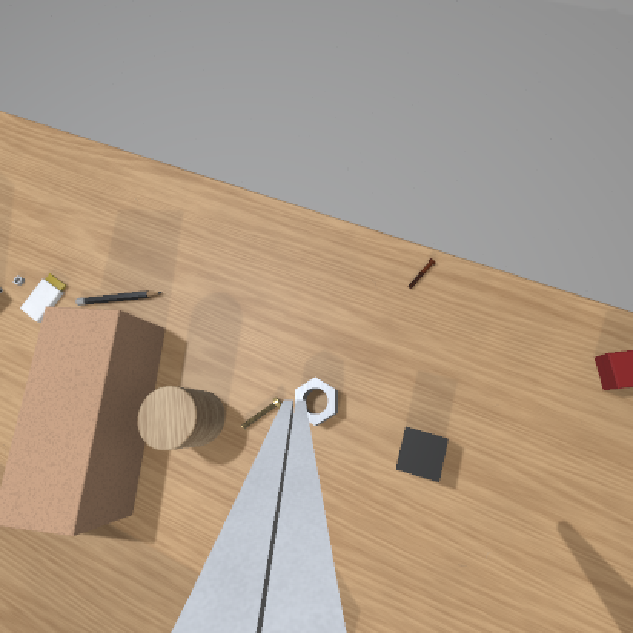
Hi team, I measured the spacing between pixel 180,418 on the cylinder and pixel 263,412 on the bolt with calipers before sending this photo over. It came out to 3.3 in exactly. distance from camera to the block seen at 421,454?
15.2 in.
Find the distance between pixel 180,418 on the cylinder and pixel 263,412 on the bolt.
3.3 in.
